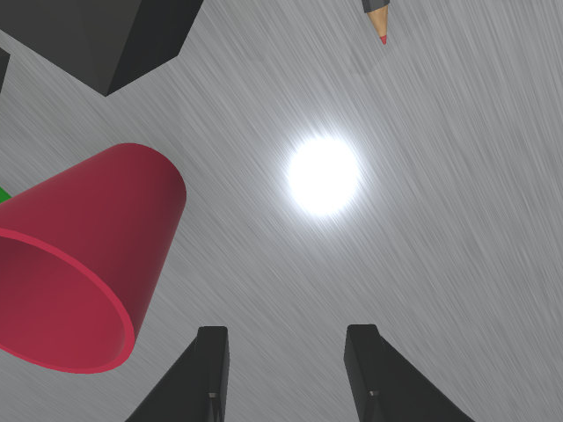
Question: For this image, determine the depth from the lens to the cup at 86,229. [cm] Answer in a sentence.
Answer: Seen from the camera, the cup at 86,229 lies at a depth of 10.2 cm.

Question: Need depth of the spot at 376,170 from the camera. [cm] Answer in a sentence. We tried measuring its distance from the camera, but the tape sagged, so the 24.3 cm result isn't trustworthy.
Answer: Along the camera's viewing axis, the spot at 376,170 is 15.4 cm out.

